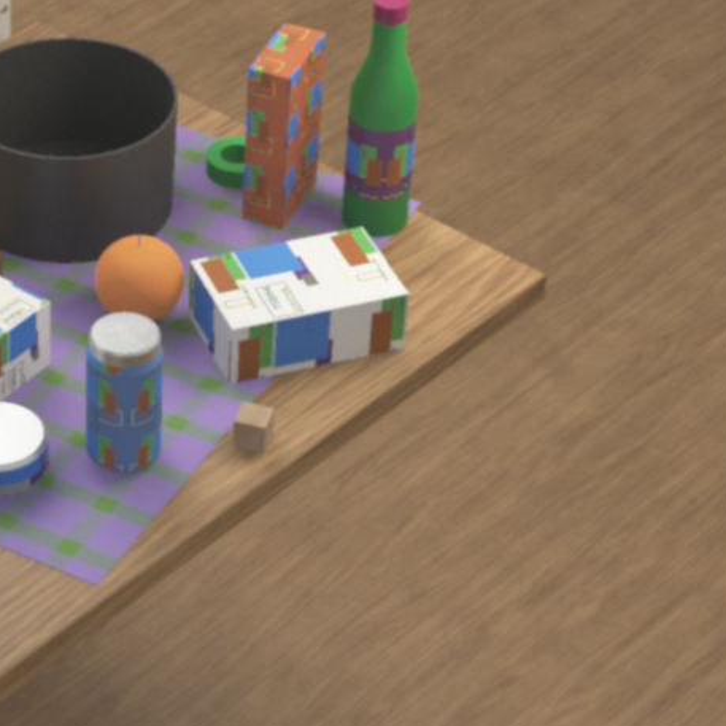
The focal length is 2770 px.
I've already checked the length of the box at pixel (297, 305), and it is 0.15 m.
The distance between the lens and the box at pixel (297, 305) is 1.98 m.
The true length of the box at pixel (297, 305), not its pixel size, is 0.15 m.
